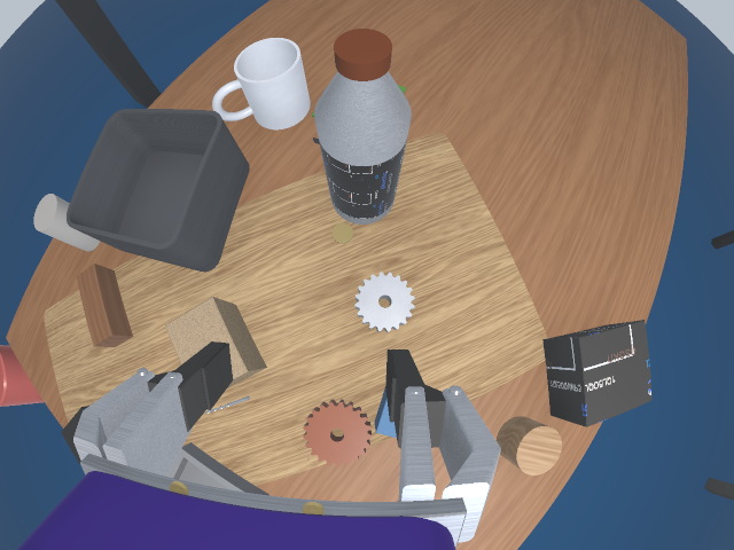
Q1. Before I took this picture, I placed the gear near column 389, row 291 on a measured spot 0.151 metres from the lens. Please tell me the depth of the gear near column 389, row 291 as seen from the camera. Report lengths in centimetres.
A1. 15.1 centimetres

